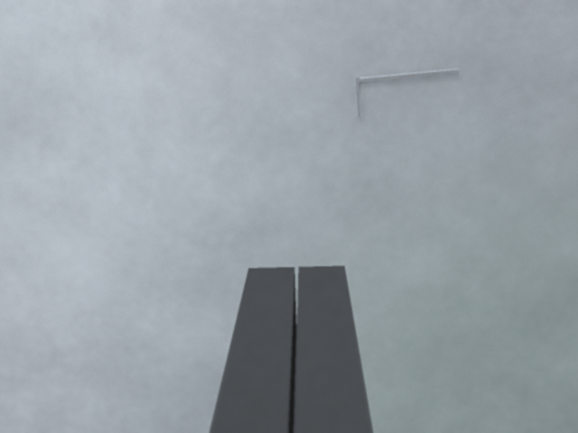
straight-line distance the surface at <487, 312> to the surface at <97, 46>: 324 millimetres
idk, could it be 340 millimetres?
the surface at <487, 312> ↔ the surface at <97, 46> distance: 324 millimetres
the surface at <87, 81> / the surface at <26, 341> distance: 210 millimetres
